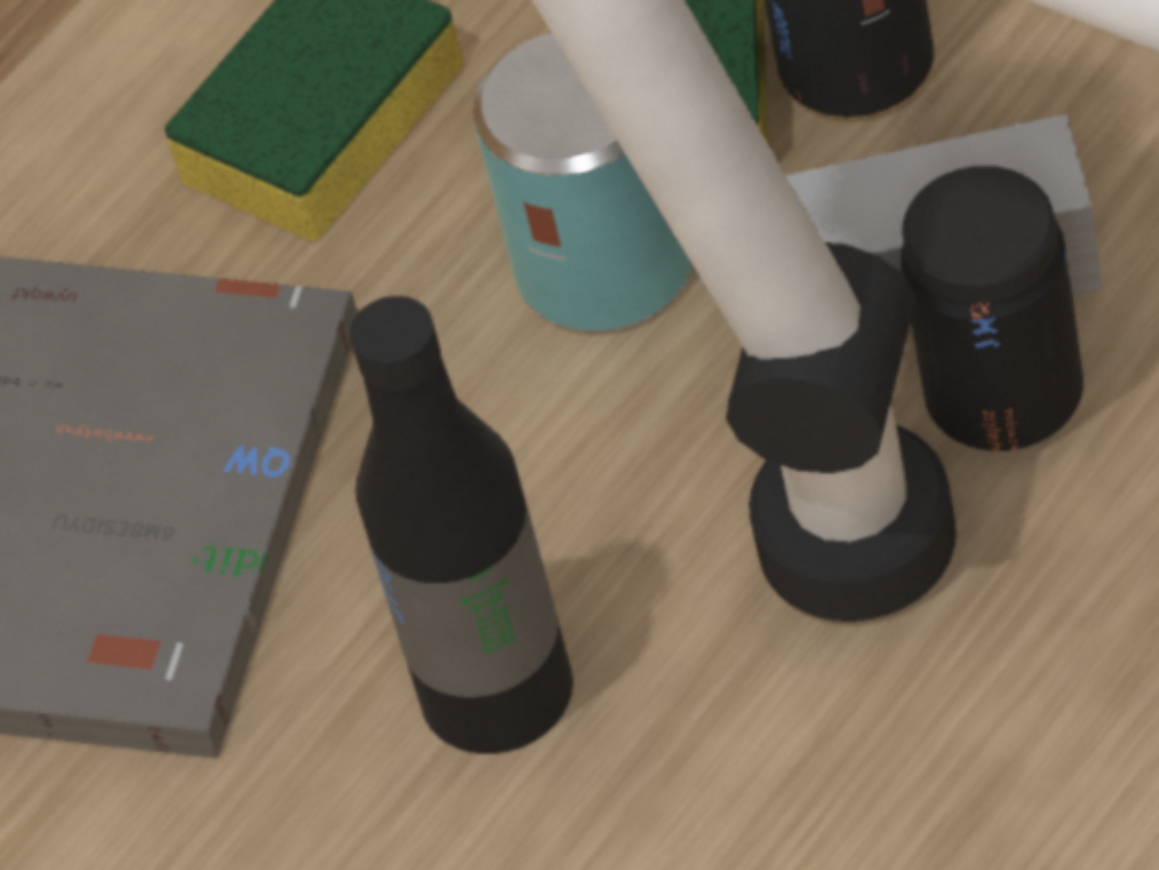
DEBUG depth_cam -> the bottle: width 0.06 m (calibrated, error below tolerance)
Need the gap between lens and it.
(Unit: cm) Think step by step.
True size ≈ 6.0 cm (as stated)
Edge pixels: (370, 547), (526, 500)
Size in pixels = √((526 − 370)² + (547 − 500)²) = 163 px
Focal length ≈ 5830 px
Depth = focal length × true size ÷ size in pixels = 5830 × 6.0 ÷ 163 = 214.6 cm
